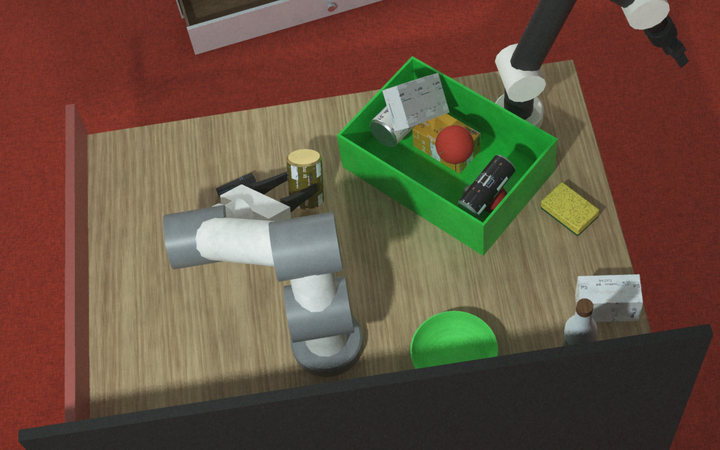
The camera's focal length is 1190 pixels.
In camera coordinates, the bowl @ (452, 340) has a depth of 2.37 metres.
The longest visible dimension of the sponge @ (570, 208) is 0.11 metres.
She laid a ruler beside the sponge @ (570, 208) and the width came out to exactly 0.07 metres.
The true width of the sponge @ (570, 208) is 0.07 metres.
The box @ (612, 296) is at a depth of 2.17 metres.
